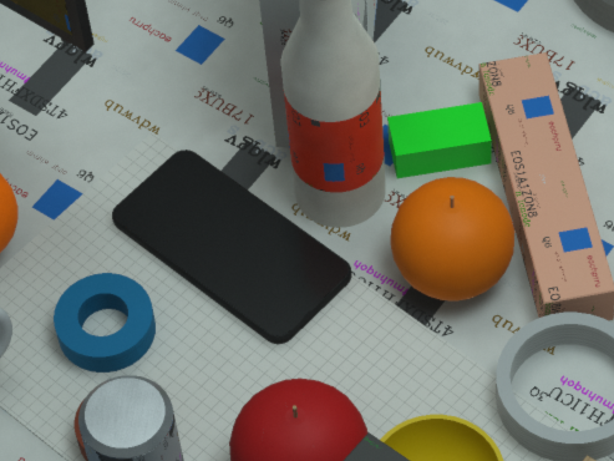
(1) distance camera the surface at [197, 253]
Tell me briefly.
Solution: I'd estimate 1.54 meters.
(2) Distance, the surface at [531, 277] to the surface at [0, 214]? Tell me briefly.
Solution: Roughly 0.34 meters in a straight line.
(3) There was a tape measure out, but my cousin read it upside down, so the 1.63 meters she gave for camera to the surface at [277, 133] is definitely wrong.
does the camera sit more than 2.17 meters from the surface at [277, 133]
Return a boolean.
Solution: False
